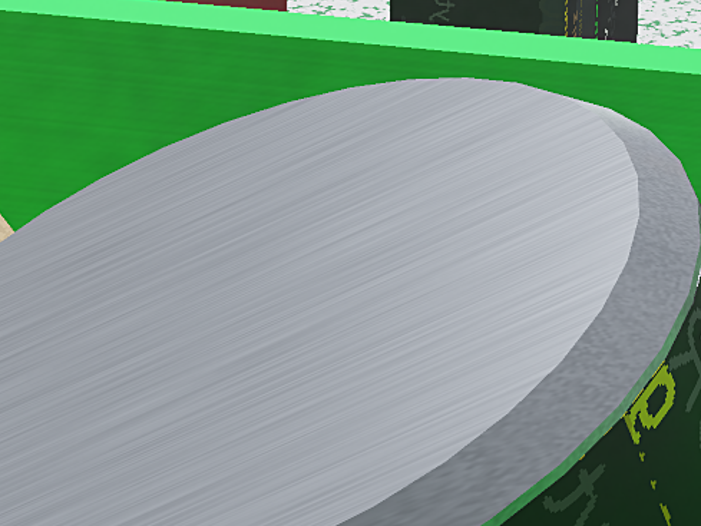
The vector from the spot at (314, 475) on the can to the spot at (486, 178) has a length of 4.1 centimeters.
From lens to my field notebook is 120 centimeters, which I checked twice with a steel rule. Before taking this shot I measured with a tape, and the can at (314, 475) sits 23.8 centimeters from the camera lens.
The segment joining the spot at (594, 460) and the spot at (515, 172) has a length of 3.9 centimeters.
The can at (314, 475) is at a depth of 23.8 centimeters.
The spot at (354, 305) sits 25.8 centimeters from the camera.
